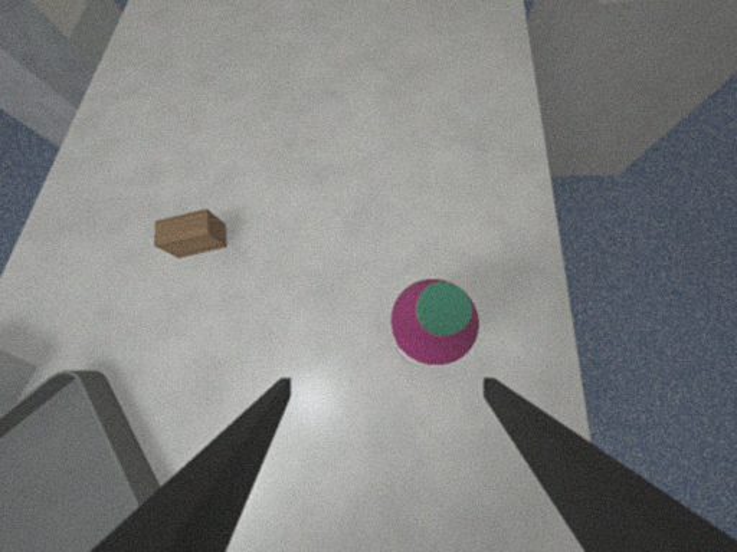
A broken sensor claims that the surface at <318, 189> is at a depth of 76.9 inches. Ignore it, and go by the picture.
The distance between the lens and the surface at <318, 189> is 14.8 inches.
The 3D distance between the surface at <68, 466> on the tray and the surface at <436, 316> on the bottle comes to 16.4 inches.
